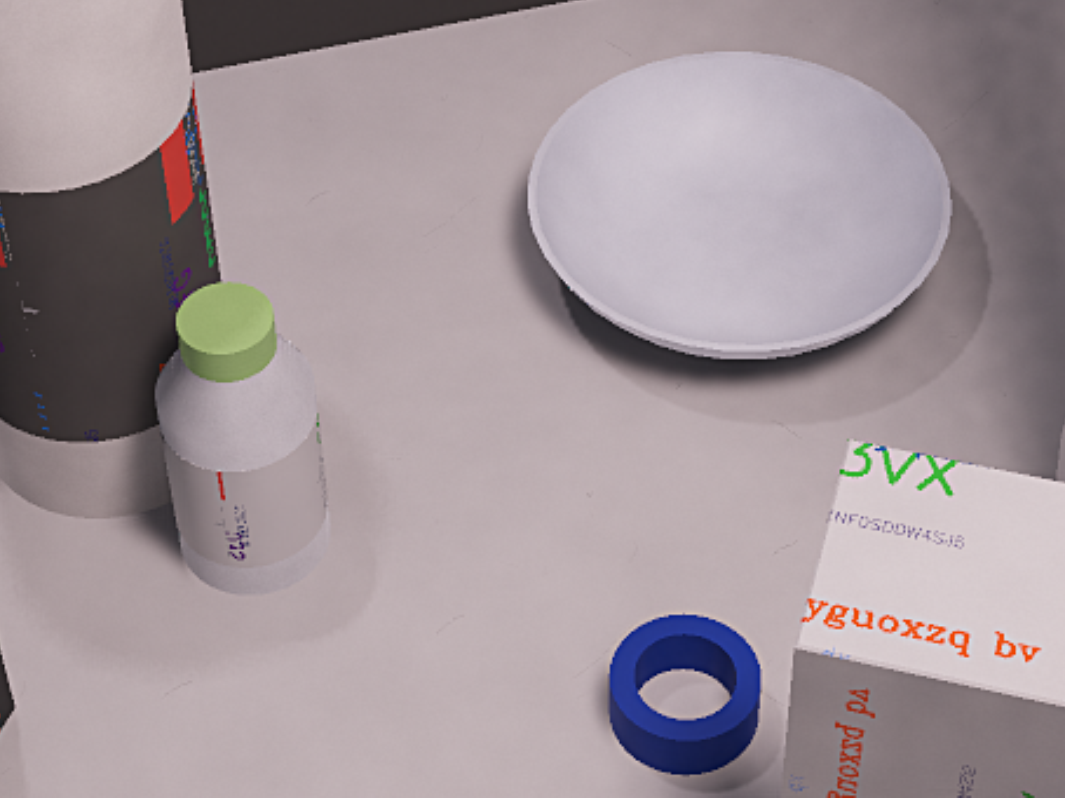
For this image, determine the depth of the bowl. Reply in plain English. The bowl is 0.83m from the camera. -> Depth: 0.83m.
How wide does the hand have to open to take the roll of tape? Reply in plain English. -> 0.037m
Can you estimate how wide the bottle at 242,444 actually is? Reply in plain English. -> 0.039m wide.
